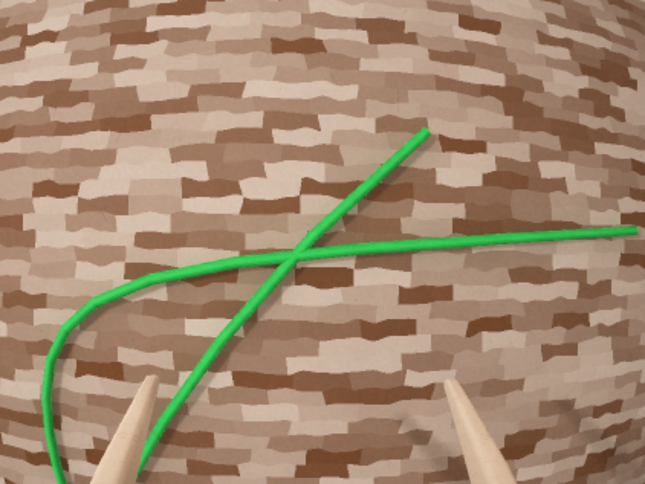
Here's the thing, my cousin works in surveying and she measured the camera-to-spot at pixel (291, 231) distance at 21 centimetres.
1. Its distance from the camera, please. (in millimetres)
I'll go with the given 210 mm.
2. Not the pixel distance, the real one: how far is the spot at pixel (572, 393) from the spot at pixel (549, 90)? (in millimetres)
183 mm
